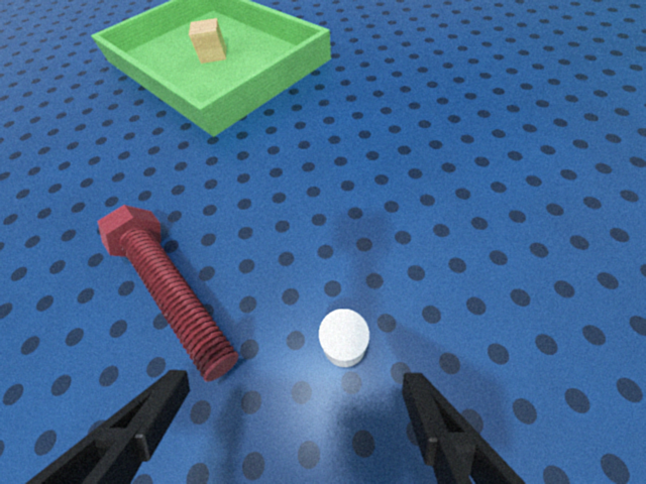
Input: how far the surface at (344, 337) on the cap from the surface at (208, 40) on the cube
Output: Roughly 34.1 cm.
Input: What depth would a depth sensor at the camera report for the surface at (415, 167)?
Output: About 22.4 cm.
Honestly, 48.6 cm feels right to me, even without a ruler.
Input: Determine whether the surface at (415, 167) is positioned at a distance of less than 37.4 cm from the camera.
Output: Yes
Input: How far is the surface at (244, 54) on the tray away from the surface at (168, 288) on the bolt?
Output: The distance is about 29.4 cm.
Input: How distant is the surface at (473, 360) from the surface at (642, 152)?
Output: The distance is about 22 cm.
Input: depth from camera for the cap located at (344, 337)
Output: 13.7 cm, roughly.
